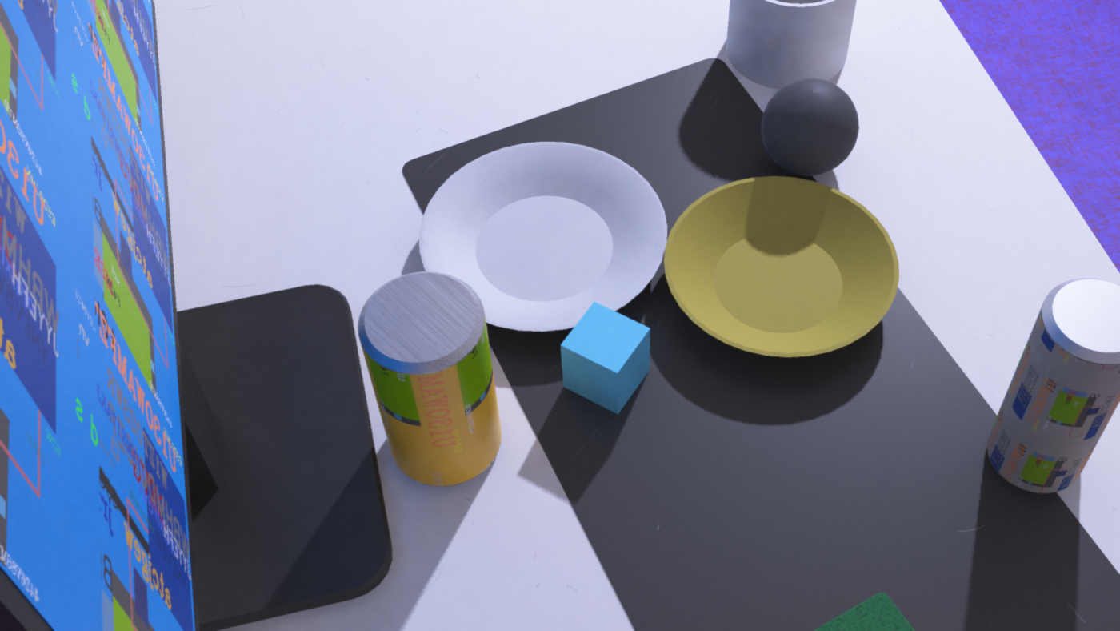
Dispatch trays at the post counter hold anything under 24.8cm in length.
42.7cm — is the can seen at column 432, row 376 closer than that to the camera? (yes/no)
No.

